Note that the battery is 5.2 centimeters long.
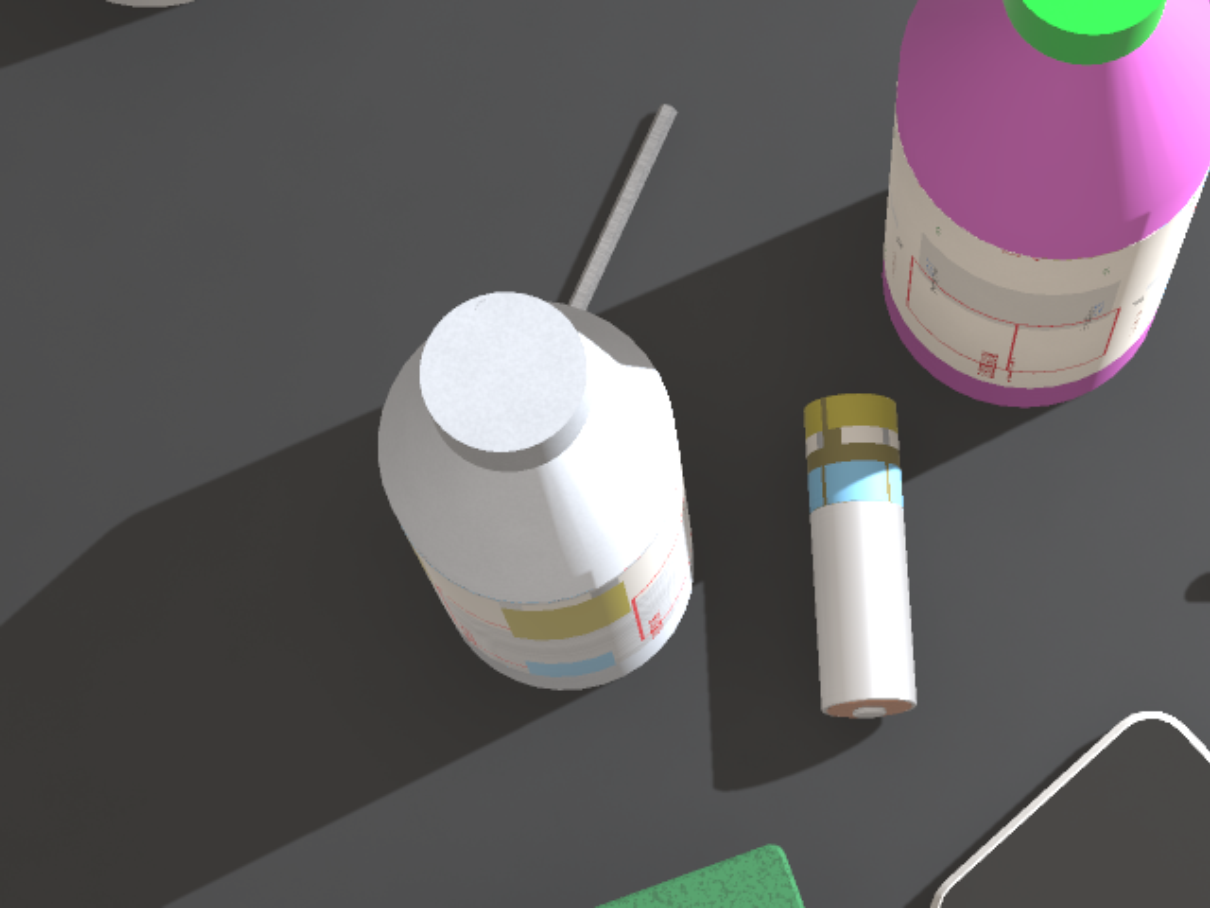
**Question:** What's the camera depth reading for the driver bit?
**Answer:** 47.8 centimeters

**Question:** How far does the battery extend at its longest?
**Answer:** 5.2 centimeters

